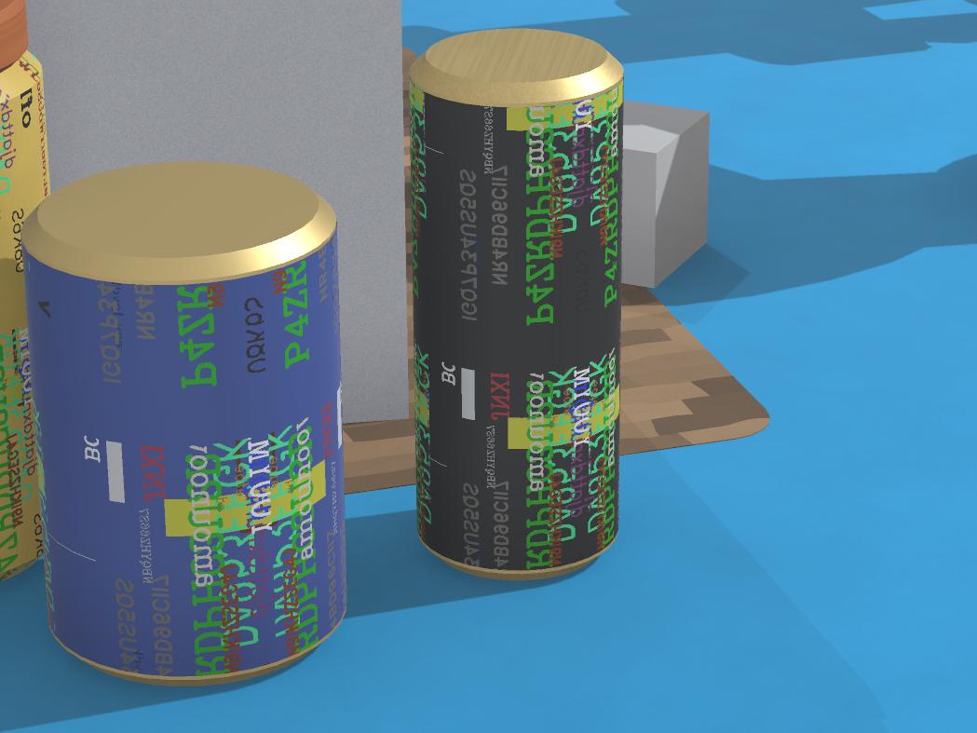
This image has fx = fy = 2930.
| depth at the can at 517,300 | 718 mm |
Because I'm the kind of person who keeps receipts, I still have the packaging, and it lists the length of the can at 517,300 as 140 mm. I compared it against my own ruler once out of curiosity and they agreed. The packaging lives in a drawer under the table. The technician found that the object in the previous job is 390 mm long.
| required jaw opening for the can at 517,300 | 52 mm |
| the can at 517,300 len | 140 mm |
